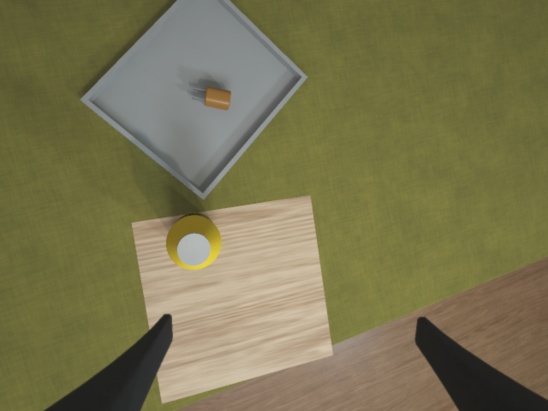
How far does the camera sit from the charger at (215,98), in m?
around 0.438 m
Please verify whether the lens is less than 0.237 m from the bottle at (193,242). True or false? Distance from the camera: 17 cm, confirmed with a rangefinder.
true
